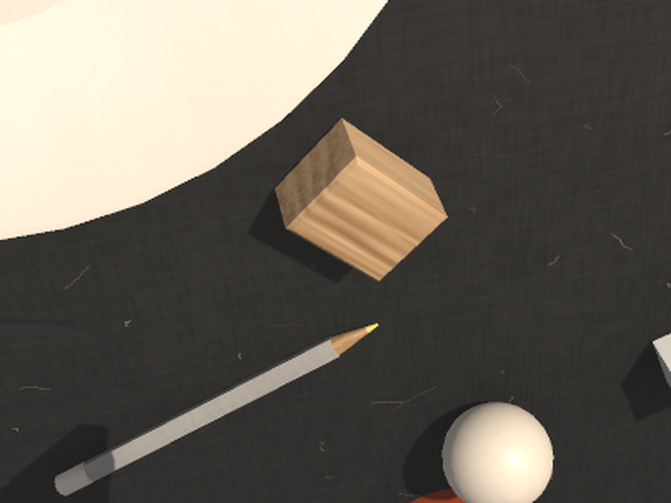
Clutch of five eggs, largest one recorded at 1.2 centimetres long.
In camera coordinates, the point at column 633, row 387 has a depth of 39 centimetres.
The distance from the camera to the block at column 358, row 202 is 28 centimetres.
